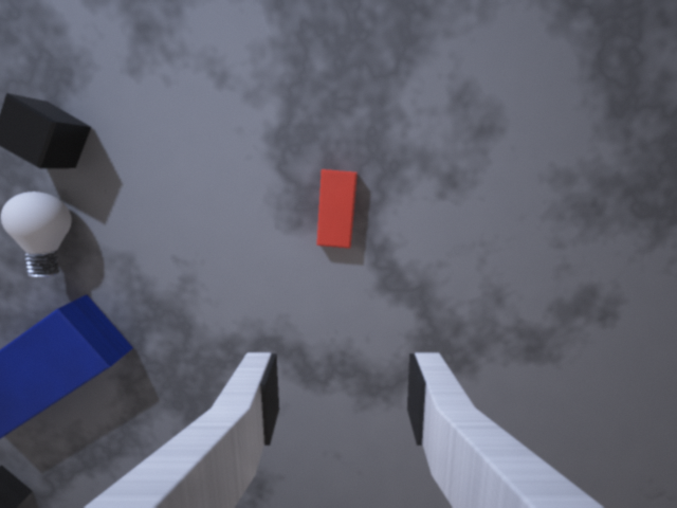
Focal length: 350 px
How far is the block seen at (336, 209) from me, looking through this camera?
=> 22.8 cm
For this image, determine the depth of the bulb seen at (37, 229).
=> 21.9 cm
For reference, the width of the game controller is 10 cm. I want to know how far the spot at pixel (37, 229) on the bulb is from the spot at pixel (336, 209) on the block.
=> 18.6 cm
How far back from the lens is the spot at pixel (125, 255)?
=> 25.4 cm
